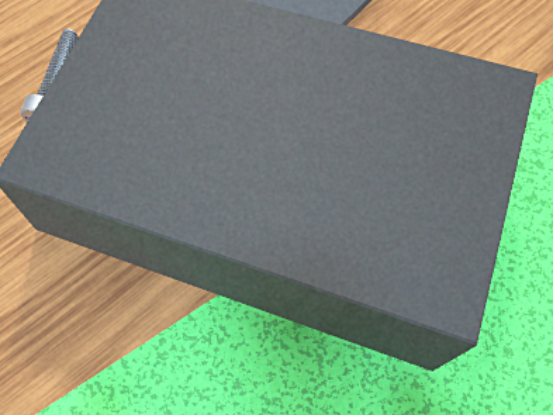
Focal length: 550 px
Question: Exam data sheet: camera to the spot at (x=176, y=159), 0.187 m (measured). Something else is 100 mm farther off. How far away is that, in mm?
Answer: 287

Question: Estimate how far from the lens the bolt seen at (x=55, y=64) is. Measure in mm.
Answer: 245

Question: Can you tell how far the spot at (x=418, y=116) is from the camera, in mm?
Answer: 199

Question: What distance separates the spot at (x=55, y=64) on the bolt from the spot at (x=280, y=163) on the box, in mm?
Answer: 126

